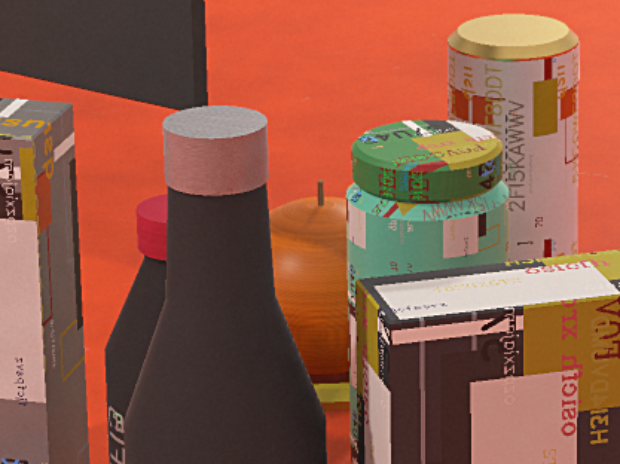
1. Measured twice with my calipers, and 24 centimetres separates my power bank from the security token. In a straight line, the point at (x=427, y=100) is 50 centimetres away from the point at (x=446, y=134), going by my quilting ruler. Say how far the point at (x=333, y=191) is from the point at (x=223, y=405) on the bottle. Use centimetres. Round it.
roughly 68 centimetres
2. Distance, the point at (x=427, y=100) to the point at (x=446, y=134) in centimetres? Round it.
50 centimetres
